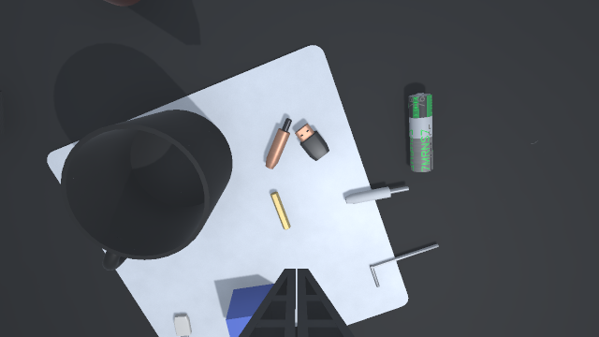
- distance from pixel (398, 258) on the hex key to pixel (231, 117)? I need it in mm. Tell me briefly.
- That's roughly 207 mm.
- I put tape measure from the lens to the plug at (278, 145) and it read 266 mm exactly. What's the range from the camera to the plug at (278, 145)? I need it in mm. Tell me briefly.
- You said it's 266 mm.
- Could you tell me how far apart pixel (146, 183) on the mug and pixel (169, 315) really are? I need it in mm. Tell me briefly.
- It comes to 142 mm.
